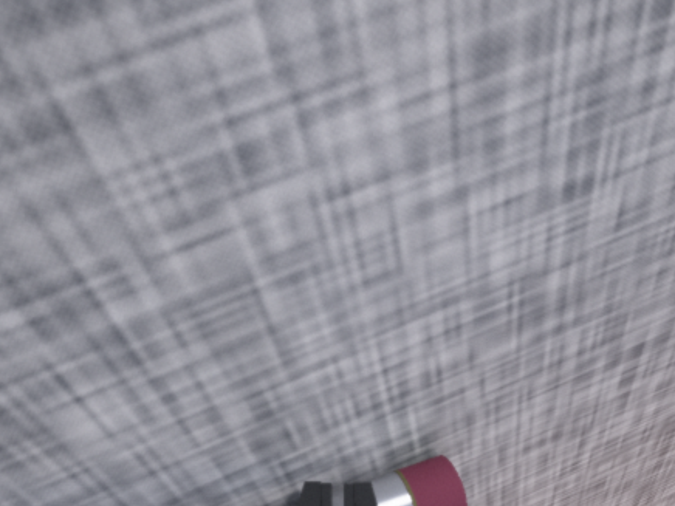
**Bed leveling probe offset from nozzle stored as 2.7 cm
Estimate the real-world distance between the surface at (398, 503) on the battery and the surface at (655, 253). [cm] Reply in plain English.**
I'd say 7.8 centimetres.

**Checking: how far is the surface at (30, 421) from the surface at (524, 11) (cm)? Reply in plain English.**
That's roughly 9.5 centimetres.

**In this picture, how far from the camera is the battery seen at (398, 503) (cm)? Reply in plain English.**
12.7 centimetres, roughly.

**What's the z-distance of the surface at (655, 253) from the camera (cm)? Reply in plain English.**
Approximately 12.1 centimetres.

